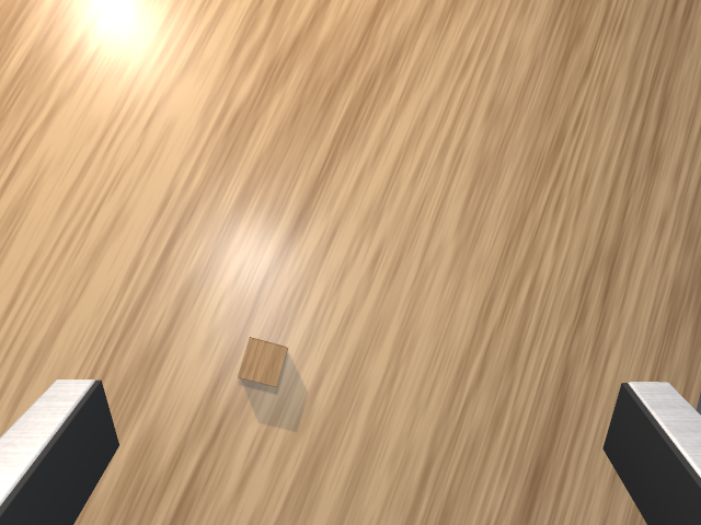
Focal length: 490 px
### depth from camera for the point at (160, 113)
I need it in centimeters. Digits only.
40.6

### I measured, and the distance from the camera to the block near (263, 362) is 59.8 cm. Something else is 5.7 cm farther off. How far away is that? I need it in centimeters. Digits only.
65.5

